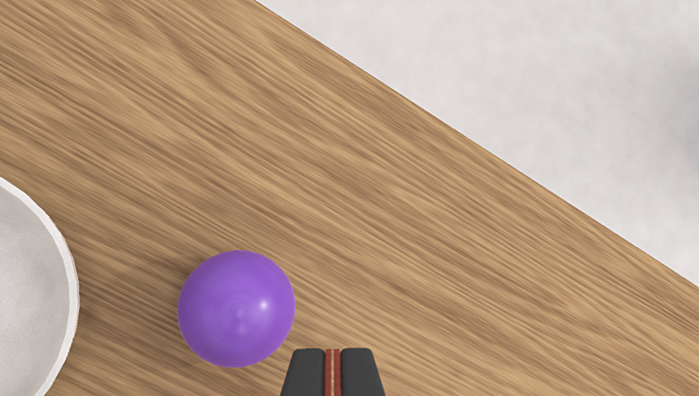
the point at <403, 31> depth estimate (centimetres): 127.5
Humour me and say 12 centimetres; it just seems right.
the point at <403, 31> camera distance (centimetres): 127.5
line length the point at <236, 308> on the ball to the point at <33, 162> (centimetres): 13.6
